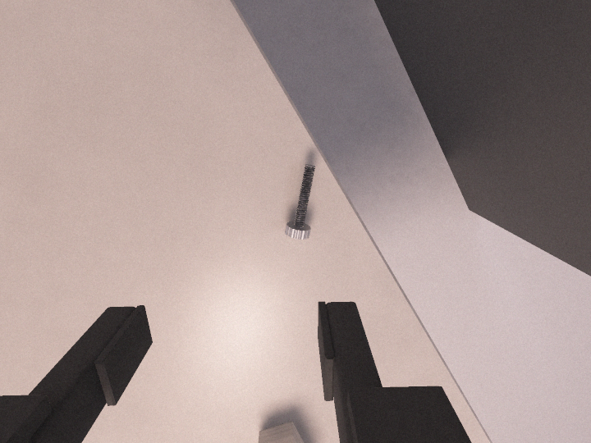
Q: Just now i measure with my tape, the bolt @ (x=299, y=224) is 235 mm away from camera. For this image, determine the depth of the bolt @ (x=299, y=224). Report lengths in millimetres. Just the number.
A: 235
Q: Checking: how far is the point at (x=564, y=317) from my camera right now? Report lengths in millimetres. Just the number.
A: 1154
